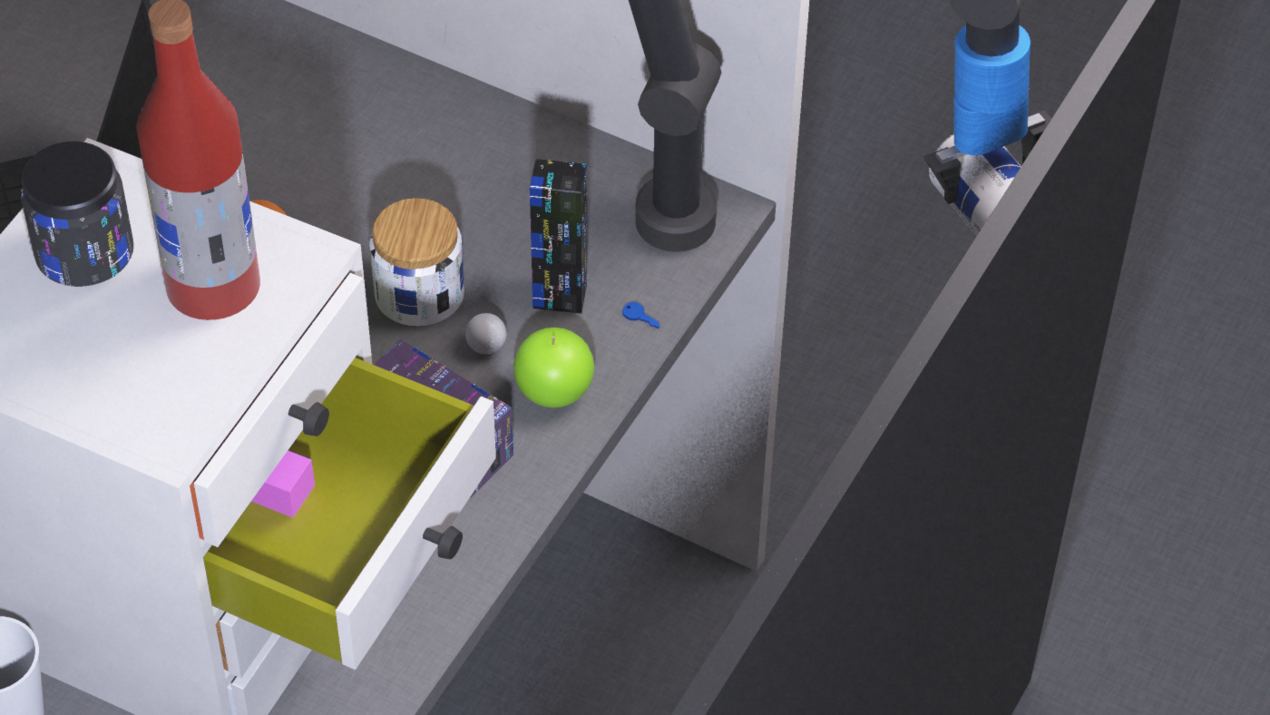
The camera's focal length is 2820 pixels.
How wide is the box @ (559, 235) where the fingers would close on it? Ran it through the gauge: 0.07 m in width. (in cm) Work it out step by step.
Physical size ≈ 7.0 cm, as given
There's nothing to calculate: the width is 7.0 cm.
